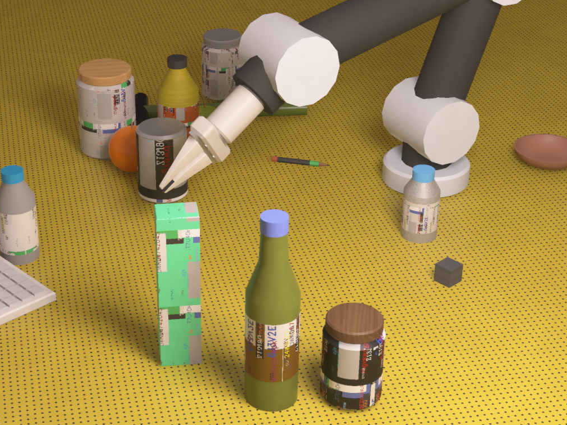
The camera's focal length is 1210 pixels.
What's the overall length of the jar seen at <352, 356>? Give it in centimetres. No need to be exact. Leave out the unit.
12
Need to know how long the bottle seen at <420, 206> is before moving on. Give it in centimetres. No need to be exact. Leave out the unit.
11
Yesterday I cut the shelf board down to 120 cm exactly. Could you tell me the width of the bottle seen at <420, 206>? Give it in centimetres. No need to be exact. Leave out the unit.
5
